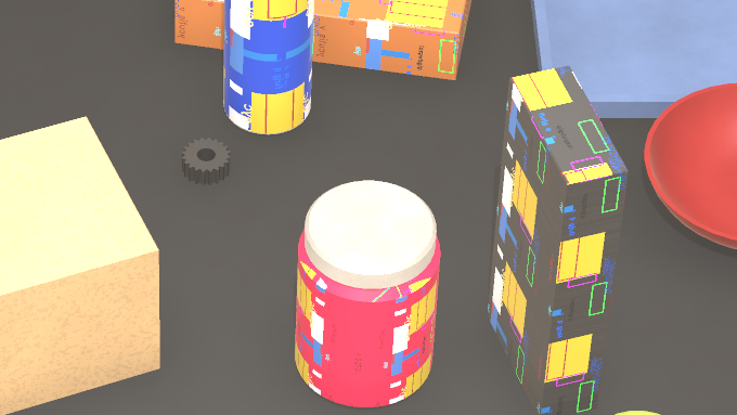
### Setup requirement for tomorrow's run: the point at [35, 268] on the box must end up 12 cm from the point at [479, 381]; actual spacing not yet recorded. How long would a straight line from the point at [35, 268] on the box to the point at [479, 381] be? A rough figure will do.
27 cm

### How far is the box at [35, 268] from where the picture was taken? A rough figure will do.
183 cm

